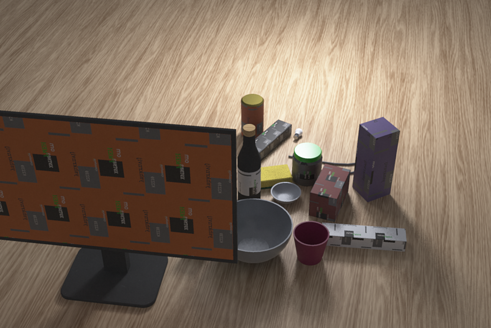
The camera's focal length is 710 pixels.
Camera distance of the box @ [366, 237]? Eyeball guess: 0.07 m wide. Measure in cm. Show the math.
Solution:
Real size ~ 5.4 cm
Endpoints: (363, 248), (364, 225)
Size in pixels = sqrt((364 - 363)**2 + (248 - 225)**2) = 23 px
Depth = focal length * real size / size in pixels = 710 * 5.4 / 23 = 166.7 cm
